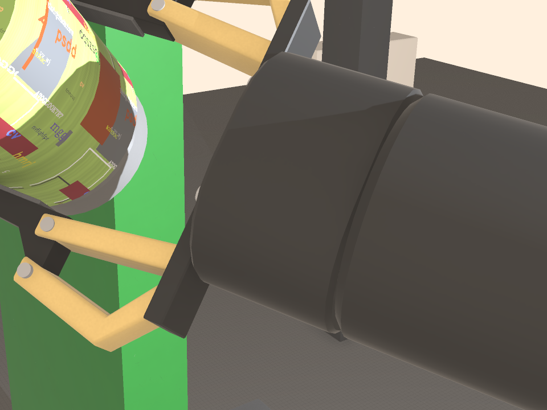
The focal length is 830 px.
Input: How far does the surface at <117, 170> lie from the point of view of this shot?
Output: Approximately 294 millimetres
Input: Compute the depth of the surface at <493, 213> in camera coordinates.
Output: Approximately 189 millimetres
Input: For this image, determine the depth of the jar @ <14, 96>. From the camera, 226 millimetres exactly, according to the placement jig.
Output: 226 millimetres
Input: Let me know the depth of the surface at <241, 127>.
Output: Approximately 217 millimetres
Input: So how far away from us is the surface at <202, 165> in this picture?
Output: Approximately 3904 millimetres
